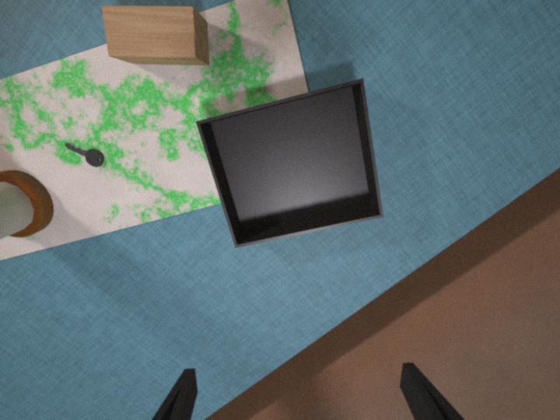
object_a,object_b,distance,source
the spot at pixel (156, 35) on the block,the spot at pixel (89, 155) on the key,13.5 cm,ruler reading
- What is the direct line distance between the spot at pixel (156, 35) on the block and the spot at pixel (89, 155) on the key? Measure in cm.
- 13.5 cm
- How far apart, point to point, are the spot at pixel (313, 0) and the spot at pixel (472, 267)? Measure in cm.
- 32.7 cm
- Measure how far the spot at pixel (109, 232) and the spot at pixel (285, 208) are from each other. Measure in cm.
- 18.4 cm
